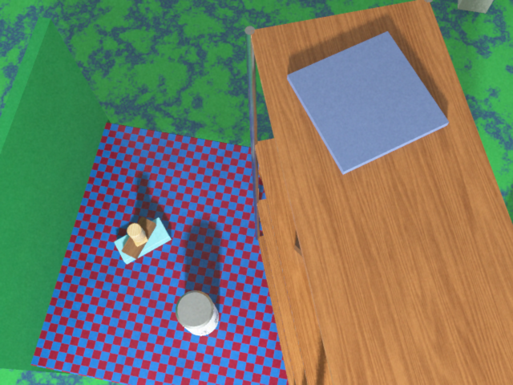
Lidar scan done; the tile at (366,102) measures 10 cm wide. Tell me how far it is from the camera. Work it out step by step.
True span: about 10.0 cm (as stated)
Opposite edges: (314, 125), (418, 76)
Span in the image = sqrt((418 - 314)^2 + (125 - 76)^2) = 115 px
Focal length: about 560 px
Depth = focal length * true span / span in the image = 560 * 10.0 / 115 = 48.7 cm
